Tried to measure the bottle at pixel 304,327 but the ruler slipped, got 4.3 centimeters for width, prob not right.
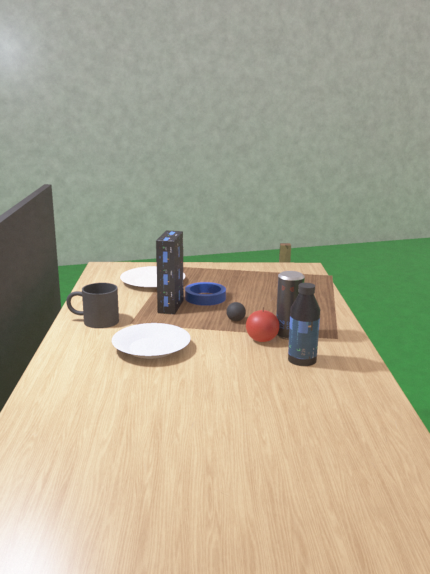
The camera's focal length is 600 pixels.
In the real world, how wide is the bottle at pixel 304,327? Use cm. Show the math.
Depth ≈ 110.9 cm
Edges: (290, 323), (318, 325)
Size in the image = √((318 - 290)² + (325 - 323)²) = 28 px
Real size = depth · size in the image / focal length = 110.9 · 28 / 600 = 5.2 cm
